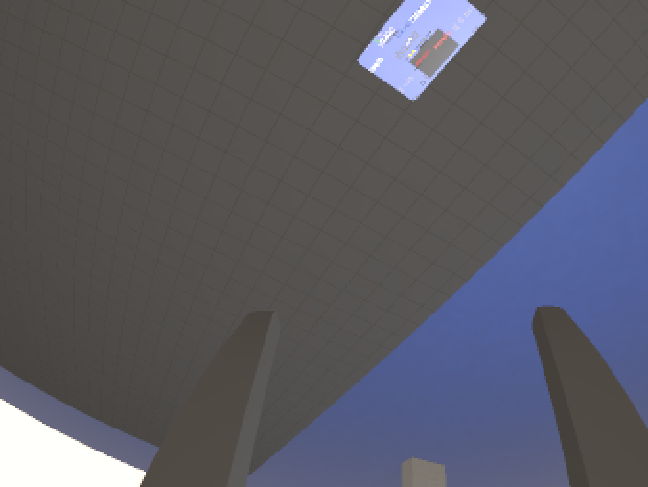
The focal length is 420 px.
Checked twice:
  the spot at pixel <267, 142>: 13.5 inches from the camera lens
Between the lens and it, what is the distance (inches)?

13.5 inches.

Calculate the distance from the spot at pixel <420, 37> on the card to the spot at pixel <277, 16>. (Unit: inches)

I get 4.2 inches.

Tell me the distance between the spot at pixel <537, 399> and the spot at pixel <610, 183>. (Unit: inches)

It comes to 55.3 inches.

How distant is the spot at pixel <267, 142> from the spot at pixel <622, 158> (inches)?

Straight line: 52.1 inches.

